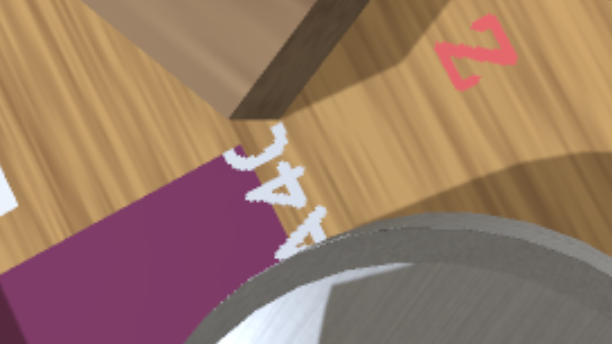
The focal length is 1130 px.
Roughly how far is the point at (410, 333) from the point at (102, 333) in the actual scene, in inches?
2.6 inches
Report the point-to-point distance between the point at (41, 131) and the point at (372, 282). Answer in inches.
2.9 inches
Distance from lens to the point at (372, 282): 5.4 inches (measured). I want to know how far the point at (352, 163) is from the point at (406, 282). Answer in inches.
1.5 inches
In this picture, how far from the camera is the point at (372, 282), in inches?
5.4 inches
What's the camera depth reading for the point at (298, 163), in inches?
6.8 inches
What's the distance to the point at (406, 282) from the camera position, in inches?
5.4 inches
